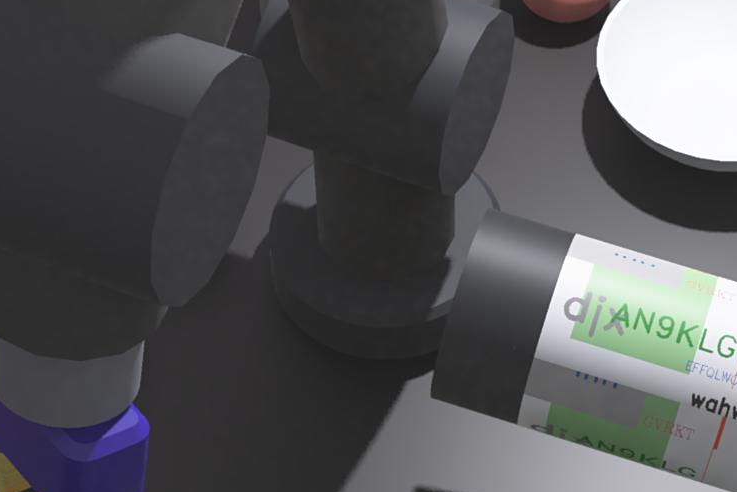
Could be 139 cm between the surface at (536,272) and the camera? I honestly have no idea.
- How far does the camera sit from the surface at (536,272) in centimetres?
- That's 114.7 cm.
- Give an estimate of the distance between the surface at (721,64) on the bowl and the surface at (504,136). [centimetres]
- I get 12.4 cm.
